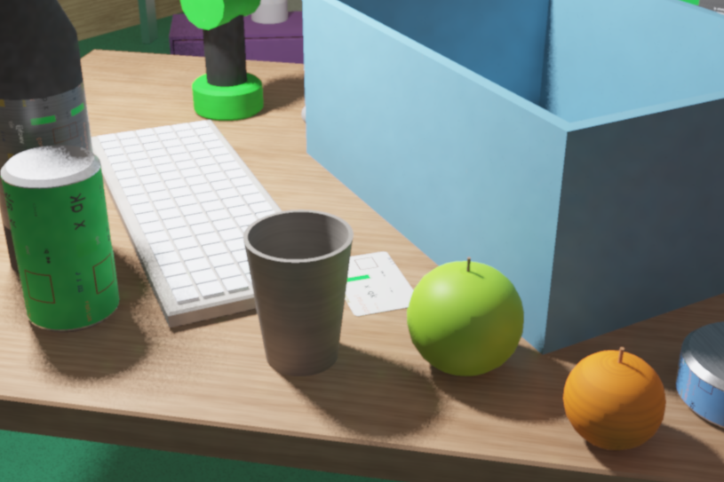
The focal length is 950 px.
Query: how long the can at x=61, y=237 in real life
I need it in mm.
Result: About 133 millimeters.
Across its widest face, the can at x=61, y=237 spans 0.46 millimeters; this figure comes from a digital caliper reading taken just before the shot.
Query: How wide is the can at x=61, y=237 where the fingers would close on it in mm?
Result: 0.46 millimeters can't be right. It looks like about 64 millimeters.
